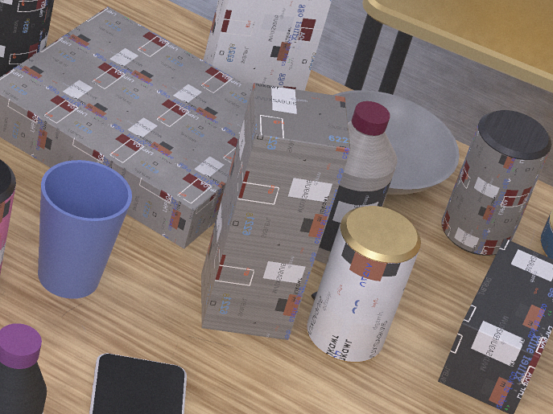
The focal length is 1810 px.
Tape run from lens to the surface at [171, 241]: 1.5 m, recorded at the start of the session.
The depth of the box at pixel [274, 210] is 1.35 m.
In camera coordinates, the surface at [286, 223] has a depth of 1.36 m.
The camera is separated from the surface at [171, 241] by 1.5 m.
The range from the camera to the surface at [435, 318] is 1.5 m.
